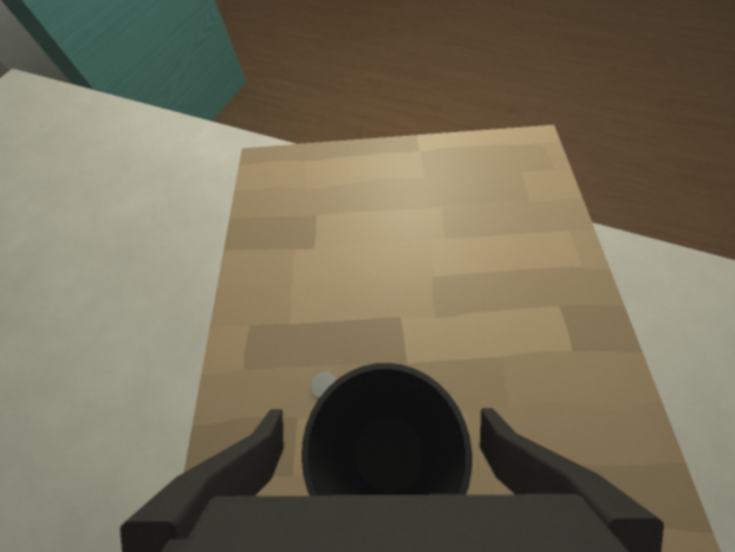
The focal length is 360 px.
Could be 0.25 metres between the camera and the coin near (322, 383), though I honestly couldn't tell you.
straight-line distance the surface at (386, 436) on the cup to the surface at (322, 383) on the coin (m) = 0.065
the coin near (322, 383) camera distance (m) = 0.289
